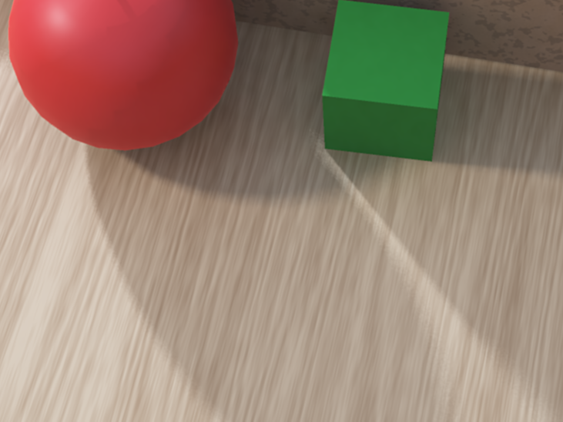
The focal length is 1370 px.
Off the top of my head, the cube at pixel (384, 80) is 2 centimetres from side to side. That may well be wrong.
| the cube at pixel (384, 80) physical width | 4 centimetres |
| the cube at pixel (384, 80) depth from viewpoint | 45 centimetres |
